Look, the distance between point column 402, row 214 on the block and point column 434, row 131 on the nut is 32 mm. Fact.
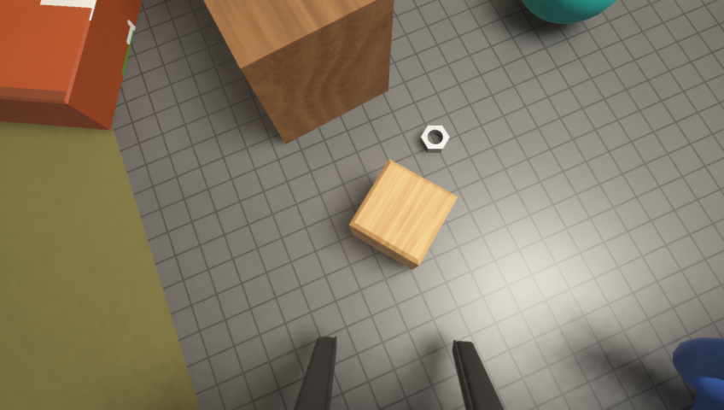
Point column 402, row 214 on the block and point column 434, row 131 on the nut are 32 mm apart.
